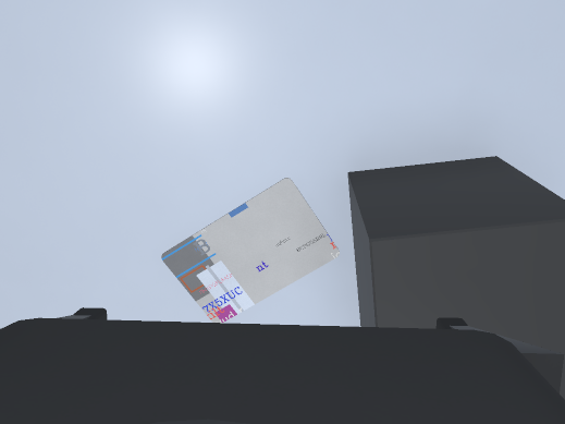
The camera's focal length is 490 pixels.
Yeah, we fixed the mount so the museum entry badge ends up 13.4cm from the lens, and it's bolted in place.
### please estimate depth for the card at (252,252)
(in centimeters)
27.4

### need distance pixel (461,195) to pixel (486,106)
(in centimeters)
6.7

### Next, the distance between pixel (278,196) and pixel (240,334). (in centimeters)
16.3

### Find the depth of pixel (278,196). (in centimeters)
26.2

